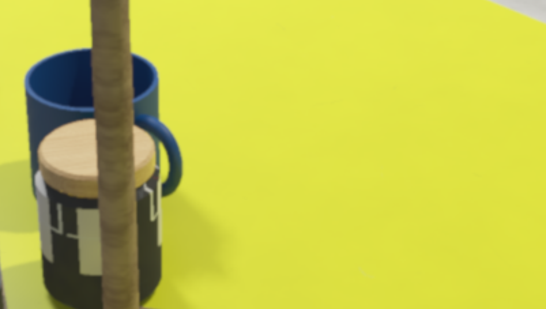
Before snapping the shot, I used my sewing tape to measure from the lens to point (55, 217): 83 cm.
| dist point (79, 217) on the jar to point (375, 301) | 20 cm |
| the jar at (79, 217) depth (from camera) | 82 cm |
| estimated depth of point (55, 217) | 83 cm |
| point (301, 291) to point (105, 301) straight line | 19 cm |
